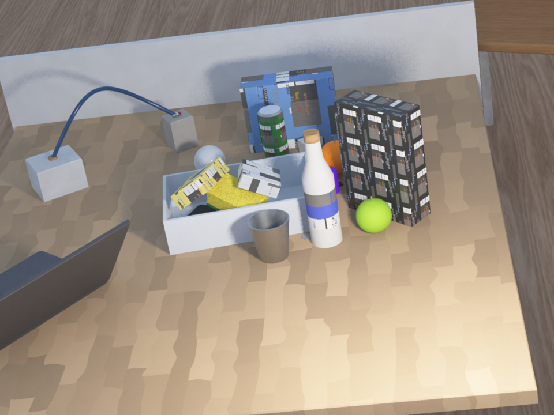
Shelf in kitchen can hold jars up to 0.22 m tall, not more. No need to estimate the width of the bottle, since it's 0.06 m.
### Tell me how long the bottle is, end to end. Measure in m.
0.24 m.

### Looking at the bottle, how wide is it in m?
0.06 m.

